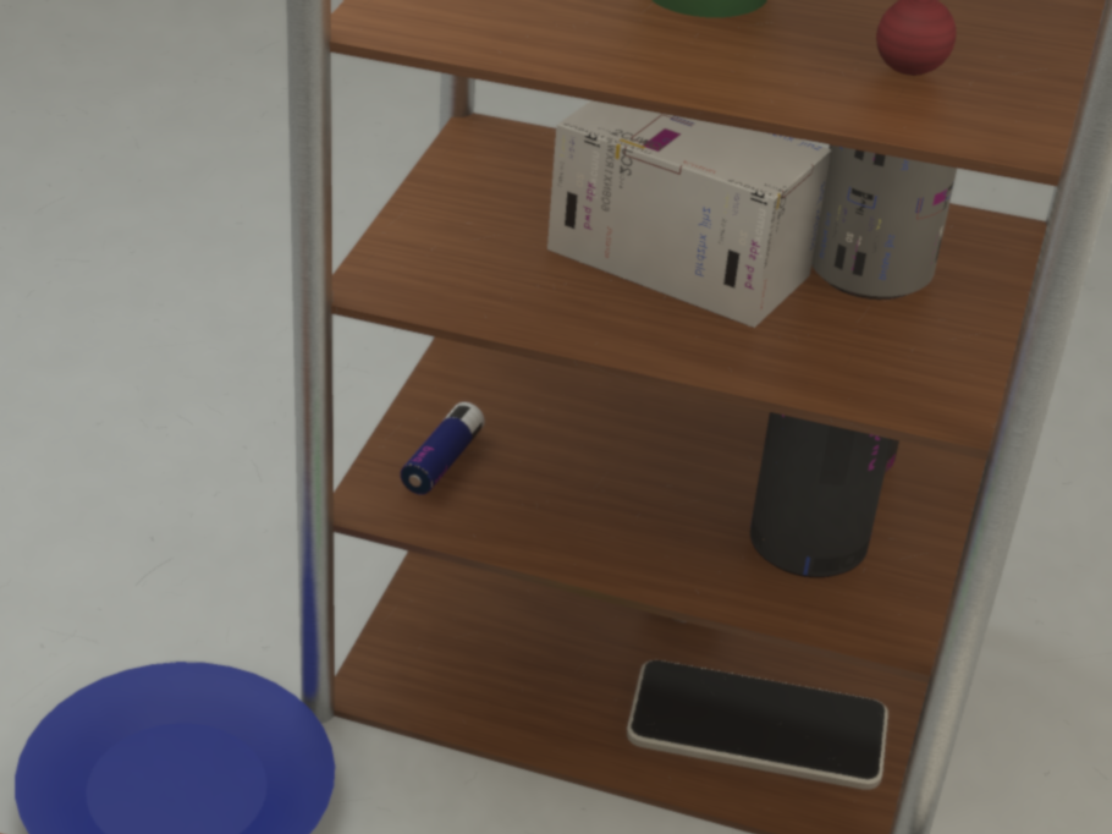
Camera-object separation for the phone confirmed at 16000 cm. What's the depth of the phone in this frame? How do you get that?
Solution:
16000 cm can't be right, so I'll go by the picture.
Real size ~ 15.1 cm
Opposite edges: (635, 700), (884, 747)
Apparent size = sqrt((884 - 635)**2 + (747 - 700)**2) = 253 px
Focal length ~ 1990 px
Depth = focal length * real size / apparent size = 1990 * 15.1 / 253 = 118.8 cm
